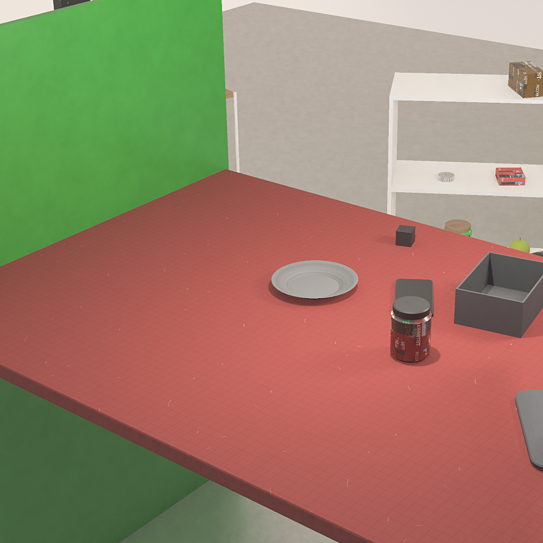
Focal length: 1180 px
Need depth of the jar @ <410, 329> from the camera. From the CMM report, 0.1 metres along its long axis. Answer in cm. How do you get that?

Actual span = 10.0 cm (given)
Endpoints: (410, 362), (411, 296)
Apparent span = sqrt((411 - 410)^2 + (362 - 296)^2) = 66 px
Distance from the camera = focal length * actual span / apparent span = 1180 * 10.0 / 66 = 178.8 cm
